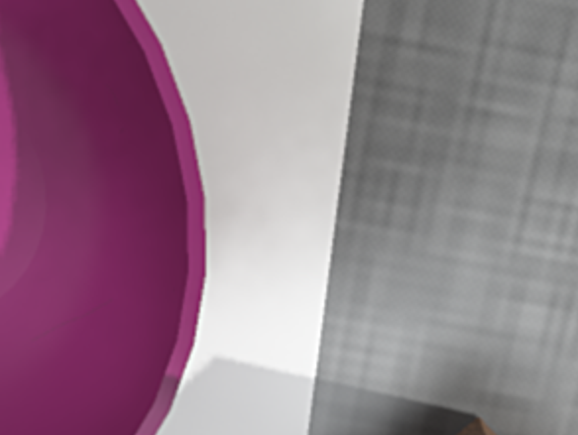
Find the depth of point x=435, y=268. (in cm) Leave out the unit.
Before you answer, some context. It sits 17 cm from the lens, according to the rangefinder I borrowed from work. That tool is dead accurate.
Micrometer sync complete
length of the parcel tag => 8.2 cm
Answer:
17
